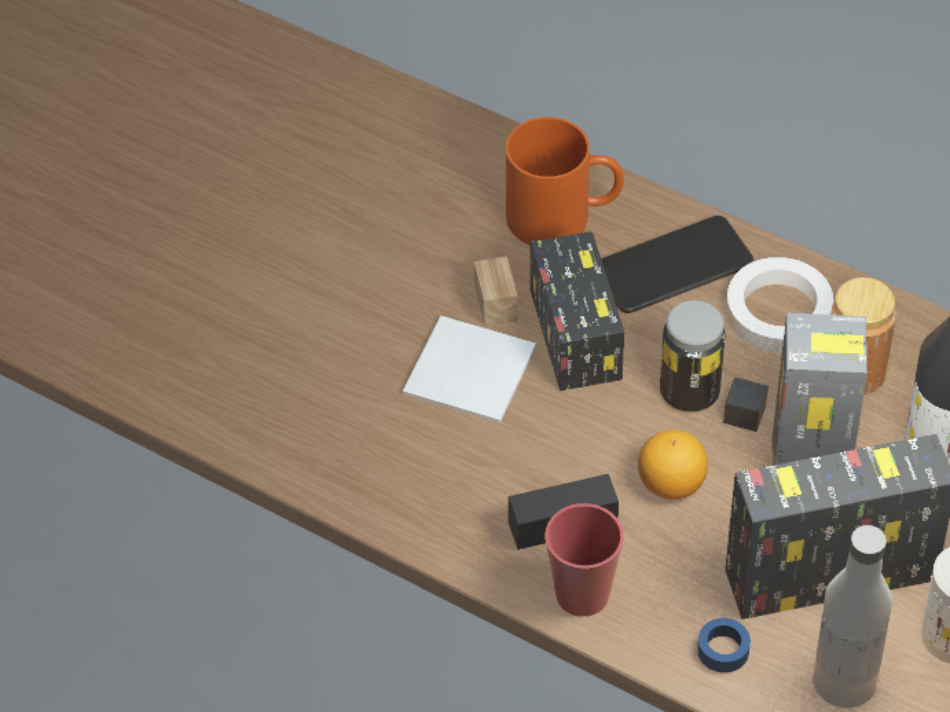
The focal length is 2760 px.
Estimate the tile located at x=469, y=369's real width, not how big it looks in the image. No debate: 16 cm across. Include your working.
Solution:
True span: about 16.0 cm (from the question)
So the width is 16.0 cm.
